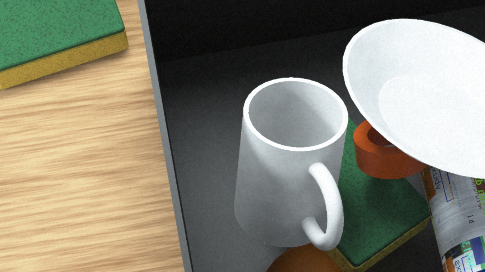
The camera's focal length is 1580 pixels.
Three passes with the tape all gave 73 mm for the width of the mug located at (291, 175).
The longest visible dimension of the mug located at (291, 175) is 125 mm.
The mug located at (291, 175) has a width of 73 mm.
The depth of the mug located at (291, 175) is 1113 mm.
